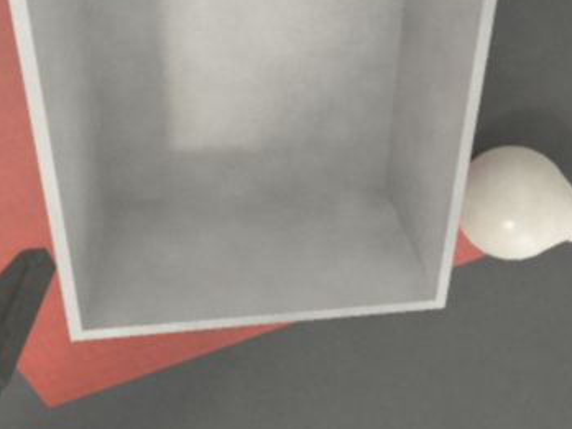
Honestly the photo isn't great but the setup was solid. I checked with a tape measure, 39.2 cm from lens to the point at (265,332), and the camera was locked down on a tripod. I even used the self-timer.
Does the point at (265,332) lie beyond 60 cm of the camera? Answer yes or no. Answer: No.
